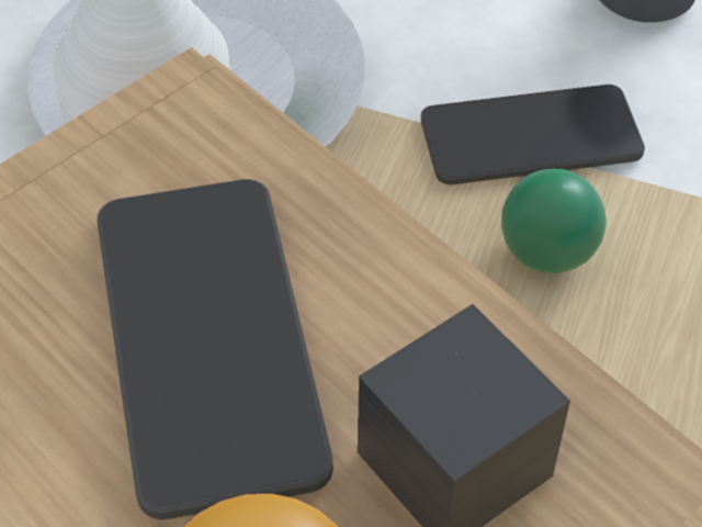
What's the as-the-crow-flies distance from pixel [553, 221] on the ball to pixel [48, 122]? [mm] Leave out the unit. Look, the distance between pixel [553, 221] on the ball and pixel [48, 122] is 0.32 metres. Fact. 320
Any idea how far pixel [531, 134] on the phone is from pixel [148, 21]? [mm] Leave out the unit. 353
